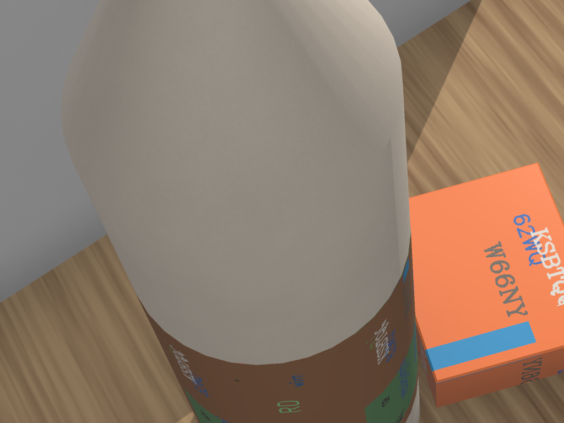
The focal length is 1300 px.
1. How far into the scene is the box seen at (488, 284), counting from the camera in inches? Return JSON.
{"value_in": 20.5}
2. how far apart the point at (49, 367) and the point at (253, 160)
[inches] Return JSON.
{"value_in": 11.2}
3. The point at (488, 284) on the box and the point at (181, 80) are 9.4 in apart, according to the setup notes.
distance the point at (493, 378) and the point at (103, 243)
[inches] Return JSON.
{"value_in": 6.6}
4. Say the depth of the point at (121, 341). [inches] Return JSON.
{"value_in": 20}
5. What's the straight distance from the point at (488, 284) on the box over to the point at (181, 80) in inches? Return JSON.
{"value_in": 9.4}
